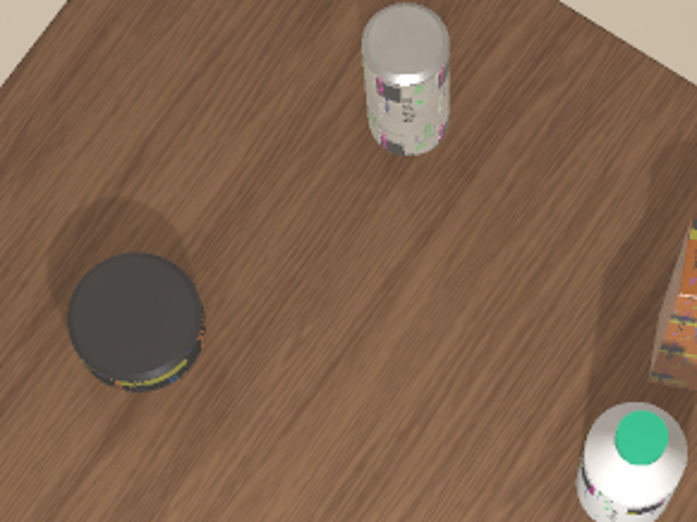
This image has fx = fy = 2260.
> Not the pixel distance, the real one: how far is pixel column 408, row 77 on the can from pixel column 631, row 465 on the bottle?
0.27 metres
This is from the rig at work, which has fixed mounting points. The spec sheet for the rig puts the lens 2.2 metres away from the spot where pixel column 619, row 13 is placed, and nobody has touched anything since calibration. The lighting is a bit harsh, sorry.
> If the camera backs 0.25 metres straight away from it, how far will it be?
2.45 metres
